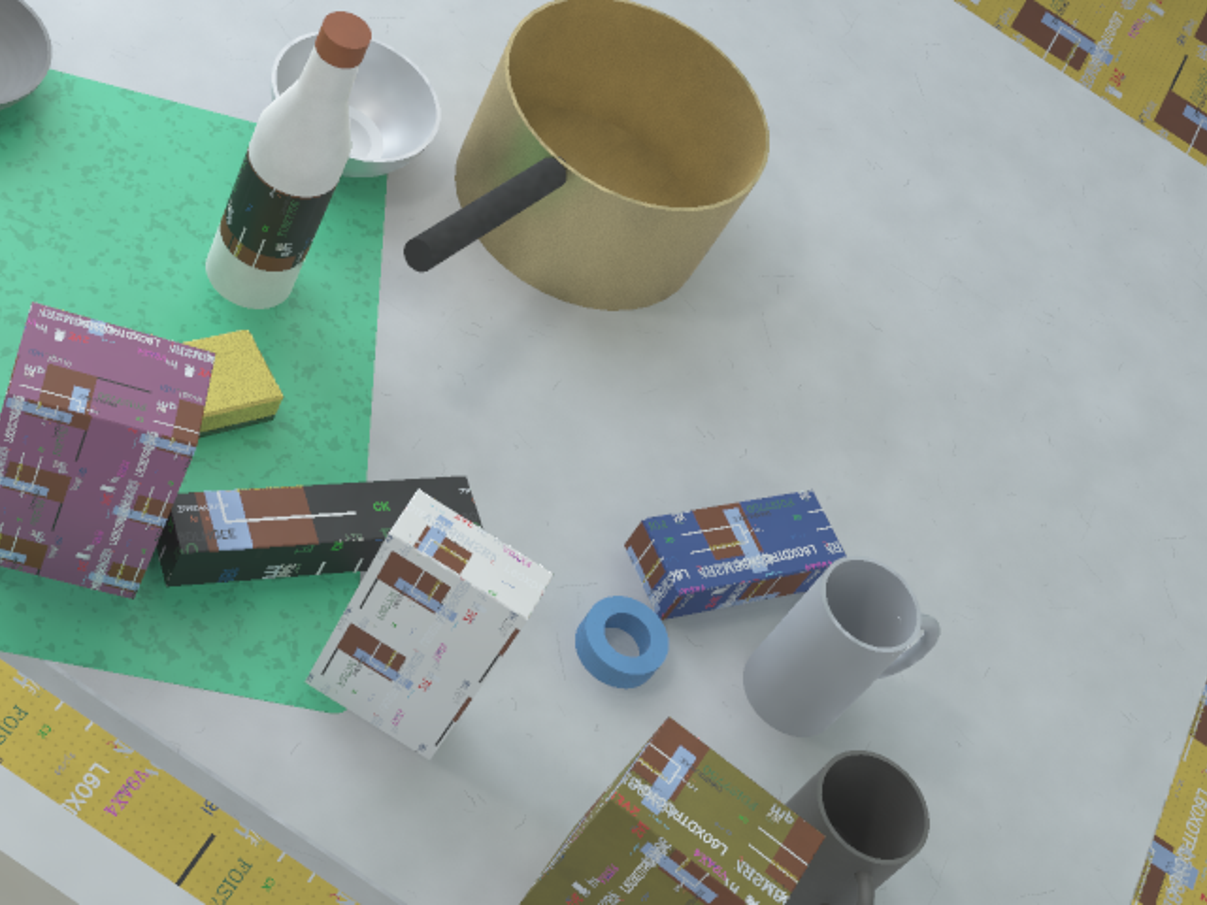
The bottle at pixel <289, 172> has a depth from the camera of 131cm.
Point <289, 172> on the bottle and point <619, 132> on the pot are 40cm apart.
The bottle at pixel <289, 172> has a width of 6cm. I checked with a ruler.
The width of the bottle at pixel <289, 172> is 6cm.
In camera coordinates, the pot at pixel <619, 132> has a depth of 171cm.
